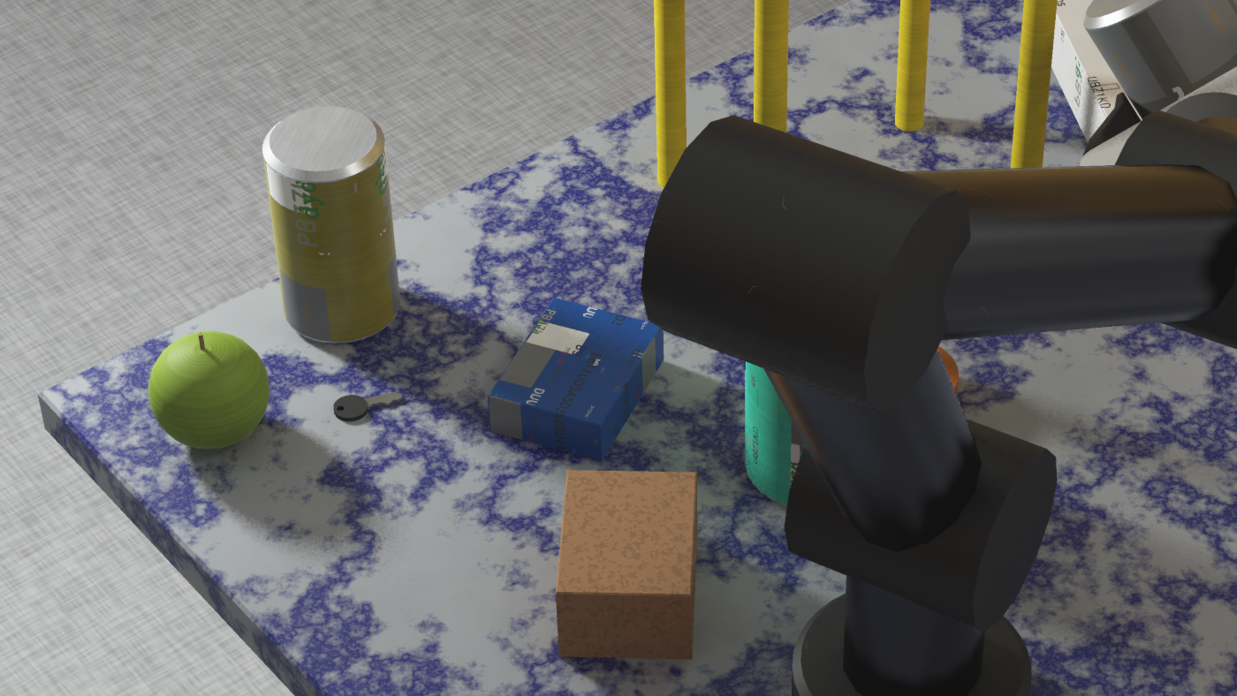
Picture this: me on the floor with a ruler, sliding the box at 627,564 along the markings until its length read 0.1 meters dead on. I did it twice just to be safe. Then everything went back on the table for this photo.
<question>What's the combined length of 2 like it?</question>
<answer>0.2 meters</answer>
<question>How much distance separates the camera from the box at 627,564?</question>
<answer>1.48 meters</answer>
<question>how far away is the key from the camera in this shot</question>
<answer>1.65 meters</answer>
